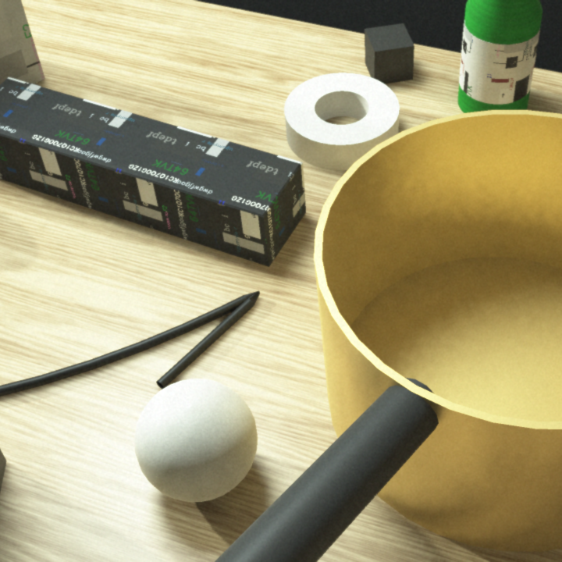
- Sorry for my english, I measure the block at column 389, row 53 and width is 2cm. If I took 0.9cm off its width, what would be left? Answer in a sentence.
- Going by the figure you gave, it's 1.1cm.
